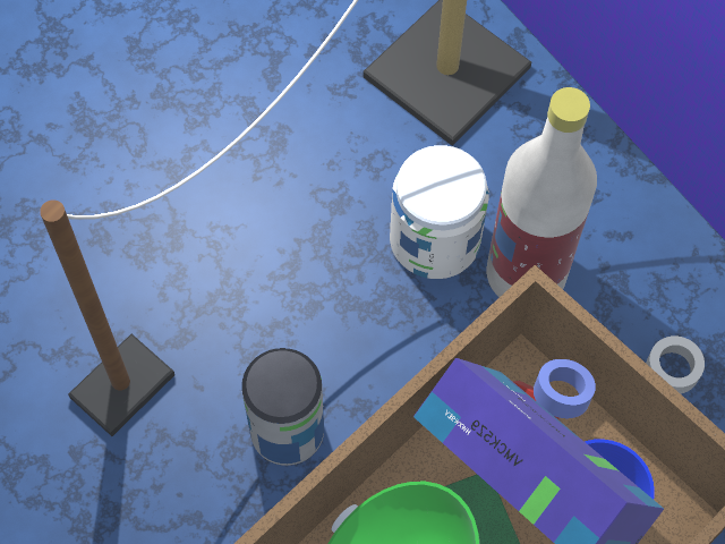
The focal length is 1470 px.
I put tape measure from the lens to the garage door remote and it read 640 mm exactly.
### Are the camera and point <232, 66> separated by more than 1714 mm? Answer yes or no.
No

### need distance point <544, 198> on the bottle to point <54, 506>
502 mm

